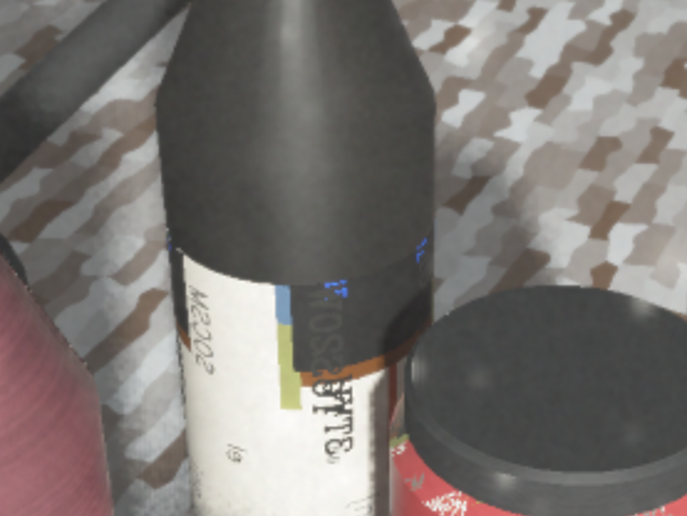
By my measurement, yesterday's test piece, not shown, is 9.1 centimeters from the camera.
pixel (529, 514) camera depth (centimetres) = 38
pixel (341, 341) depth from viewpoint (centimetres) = 45
